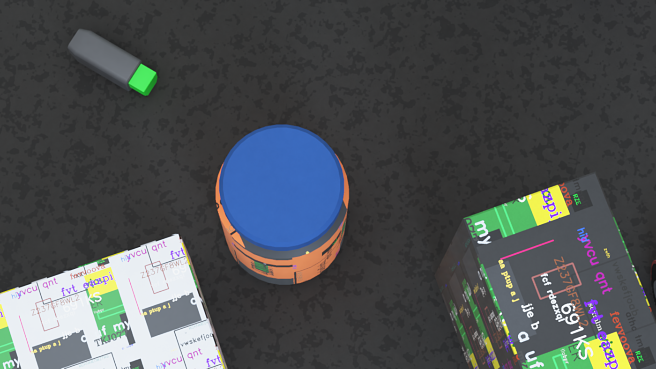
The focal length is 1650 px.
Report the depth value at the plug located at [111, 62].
88.9 centimetres
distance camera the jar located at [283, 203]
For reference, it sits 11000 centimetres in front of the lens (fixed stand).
I think there's been a mix-up: it looks like 77.8 centimetres, not 11000 centimetres.
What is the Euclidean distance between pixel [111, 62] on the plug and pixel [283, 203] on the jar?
16.5 centimetres
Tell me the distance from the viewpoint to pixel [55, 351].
79.8 centimetres
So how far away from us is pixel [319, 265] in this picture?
85 centimetres
